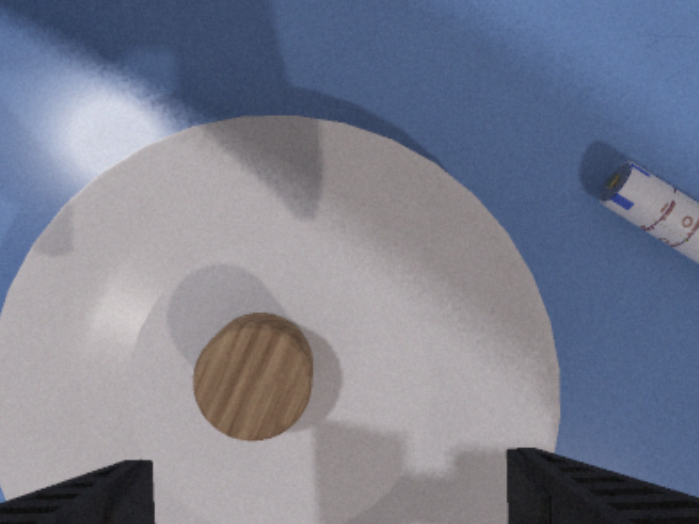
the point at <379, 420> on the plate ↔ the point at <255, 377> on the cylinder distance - 5.7 centimetres
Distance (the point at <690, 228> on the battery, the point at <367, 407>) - 13.4 centimetres
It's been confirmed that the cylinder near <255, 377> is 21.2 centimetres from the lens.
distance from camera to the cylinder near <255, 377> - 21.2 centimetres
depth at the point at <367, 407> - 24.2 centimetres
